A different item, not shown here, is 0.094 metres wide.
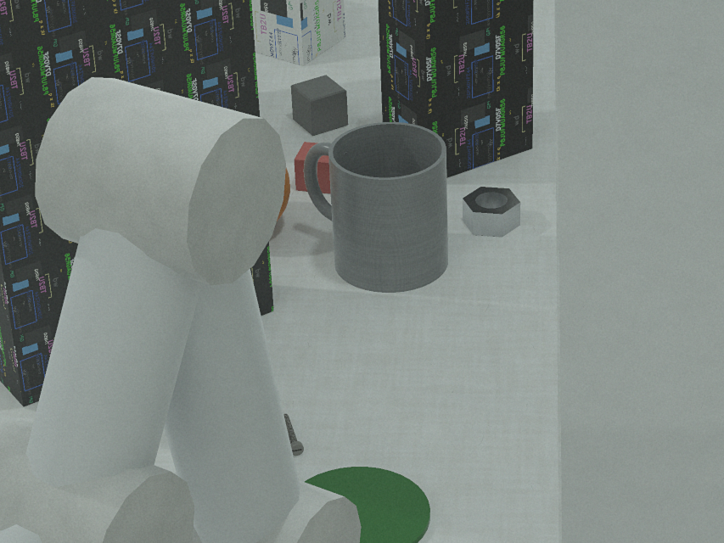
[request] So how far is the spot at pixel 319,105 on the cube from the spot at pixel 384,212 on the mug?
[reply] About 0.25 metres
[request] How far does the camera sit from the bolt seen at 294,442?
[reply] About 1.38 metres
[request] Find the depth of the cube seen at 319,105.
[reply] About 1.73 metres
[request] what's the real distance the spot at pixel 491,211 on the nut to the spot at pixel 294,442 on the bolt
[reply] About 0.3 metres
